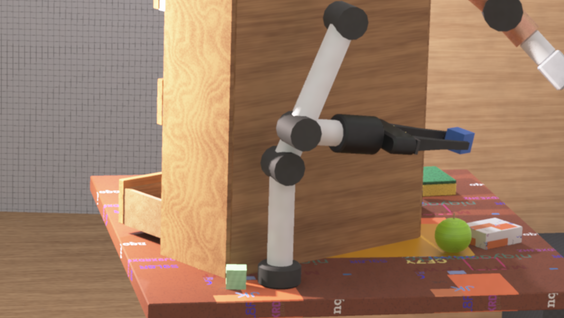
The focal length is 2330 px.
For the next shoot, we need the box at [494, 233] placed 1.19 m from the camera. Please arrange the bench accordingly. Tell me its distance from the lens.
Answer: Seen from the camera, the box at [494, 233] lies at a depth of 3.96 m.
